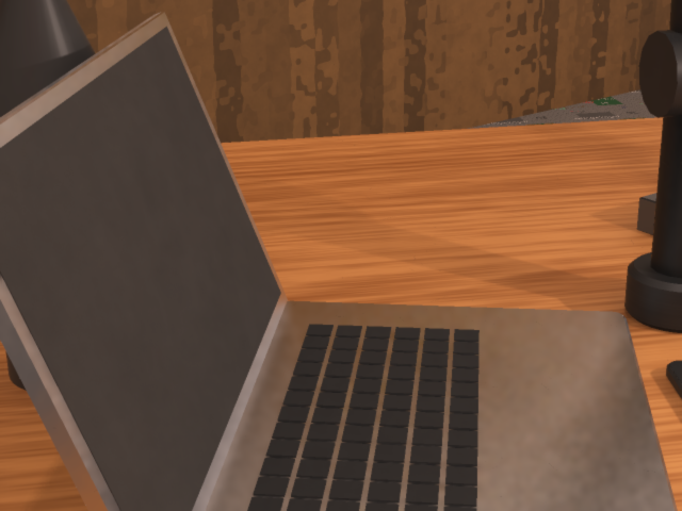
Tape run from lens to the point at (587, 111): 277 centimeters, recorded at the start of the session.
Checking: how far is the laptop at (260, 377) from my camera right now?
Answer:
The laptop at (260, 377) has a depth from the camera of 52 centimeters.
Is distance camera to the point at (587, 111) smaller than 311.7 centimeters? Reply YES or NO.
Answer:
YES
